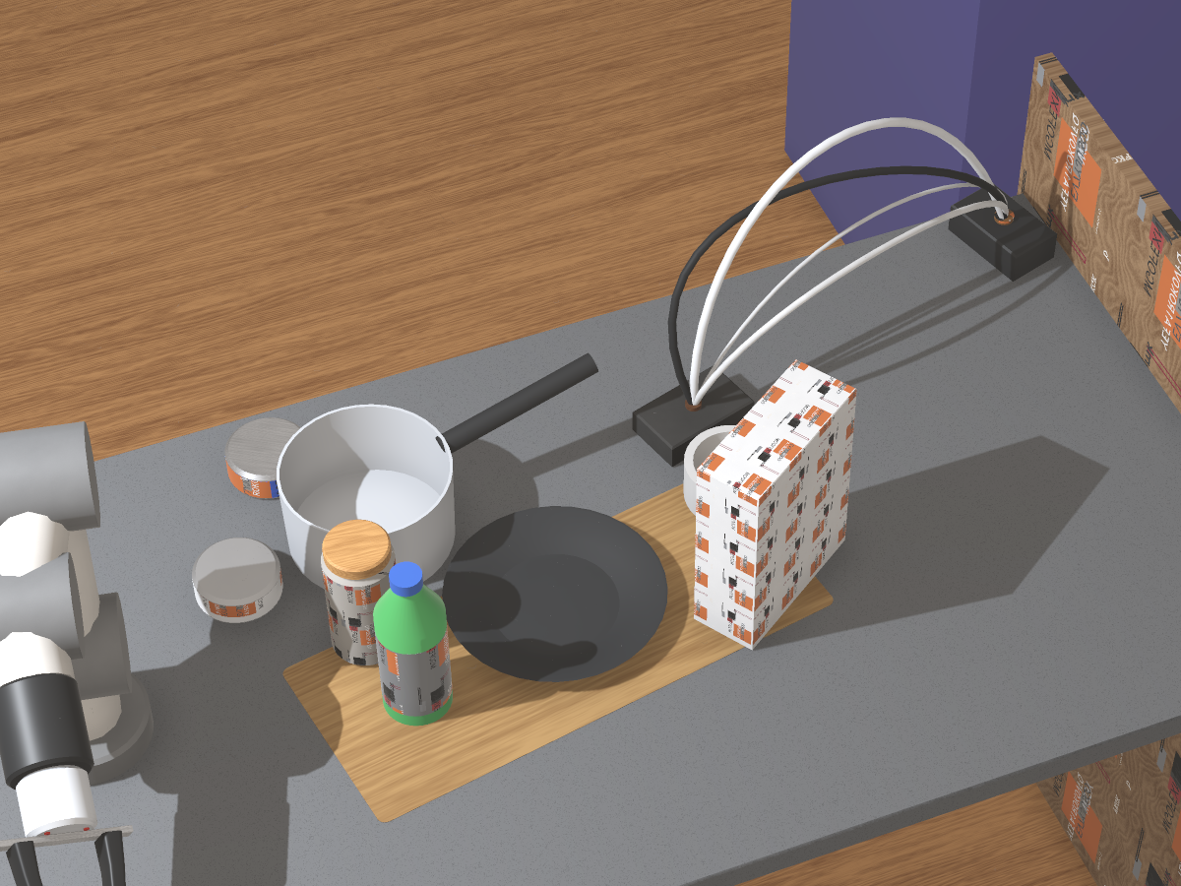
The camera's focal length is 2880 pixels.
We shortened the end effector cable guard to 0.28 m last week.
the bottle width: 0.06 m
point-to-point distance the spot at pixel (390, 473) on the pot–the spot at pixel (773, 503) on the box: 0.46 m
